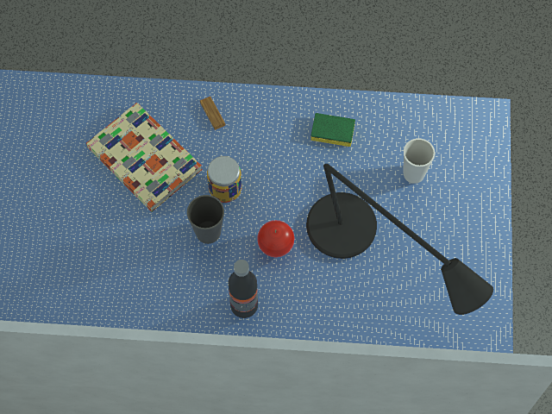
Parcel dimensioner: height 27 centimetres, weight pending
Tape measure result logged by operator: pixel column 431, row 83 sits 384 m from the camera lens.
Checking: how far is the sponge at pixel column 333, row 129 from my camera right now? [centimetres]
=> 274 centimetres
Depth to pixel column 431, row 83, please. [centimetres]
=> It looks closer to 384 centimetres, so I'd double-check that 384 m.
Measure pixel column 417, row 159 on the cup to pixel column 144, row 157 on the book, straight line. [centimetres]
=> 62 centimetres
